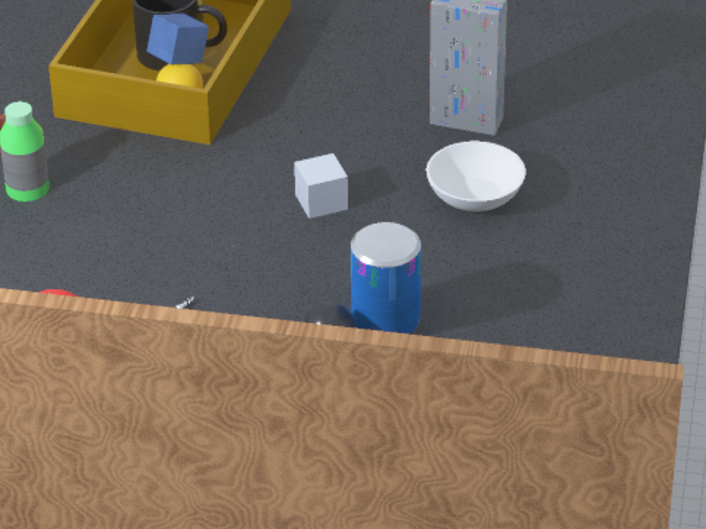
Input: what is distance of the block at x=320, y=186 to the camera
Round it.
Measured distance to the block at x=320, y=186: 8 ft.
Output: 8 ft.
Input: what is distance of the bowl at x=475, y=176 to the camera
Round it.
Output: 8 ft.
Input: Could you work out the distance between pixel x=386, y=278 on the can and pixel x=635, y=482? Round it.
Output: 1 ft.
